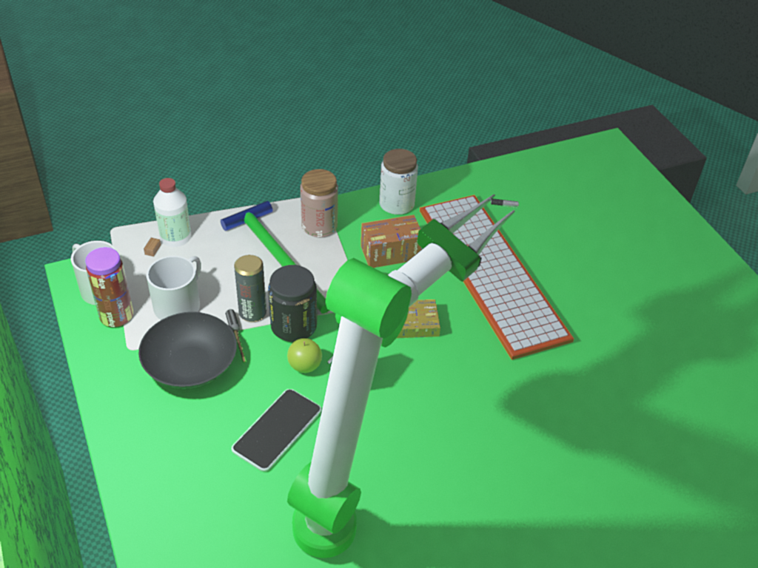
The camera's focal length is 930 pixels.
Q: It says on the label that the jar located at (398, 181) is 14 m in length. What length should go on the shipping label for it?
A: It looks closer to 0.14 m, so I'd double-check that 14 m.
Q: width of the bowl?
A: around 0.17 m
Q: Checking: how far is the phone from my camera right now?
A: around 1.59 m
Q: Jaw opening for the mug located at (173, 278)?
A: around 0.08 m
